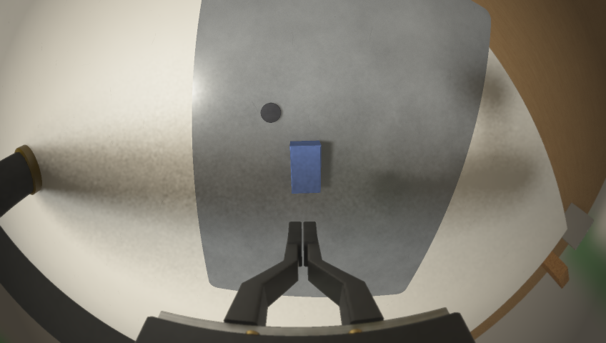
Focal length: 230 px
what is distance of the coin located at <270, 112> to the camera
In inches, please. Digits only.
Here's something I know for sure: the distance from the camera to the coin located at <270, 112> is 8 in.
8
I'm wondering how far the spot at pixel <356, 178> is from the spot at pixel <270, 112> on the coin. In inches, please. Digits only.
4.2
